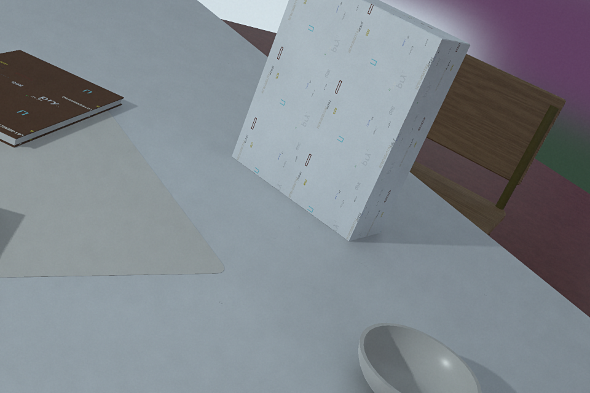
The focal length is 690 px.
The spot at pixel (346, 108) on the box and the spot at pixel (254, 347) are 11 inches apart.
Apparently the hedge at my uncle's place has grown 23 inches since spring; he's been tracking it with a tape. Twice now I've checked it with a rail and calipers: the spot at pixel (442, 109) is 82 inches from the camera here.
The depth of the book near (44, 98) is 24.9 inches.
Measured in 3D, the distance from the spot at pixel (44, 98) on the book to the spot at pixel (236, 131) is 8.5 inches.
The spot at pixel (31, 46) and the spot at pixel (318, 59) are 13.9 inches apart.
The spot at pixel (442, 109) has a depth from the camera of 82 inches.
